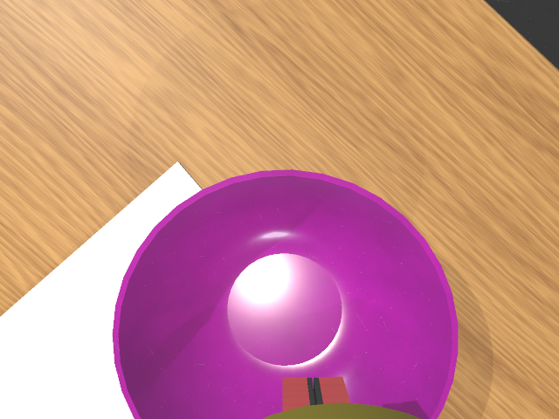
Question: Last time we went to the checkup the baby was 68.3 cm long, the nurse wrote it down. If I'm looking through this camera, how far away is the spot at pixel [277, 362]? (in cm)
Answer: 23.8

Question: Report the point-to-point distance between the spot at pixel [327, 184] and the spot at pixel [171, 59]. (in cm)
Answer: 12.8

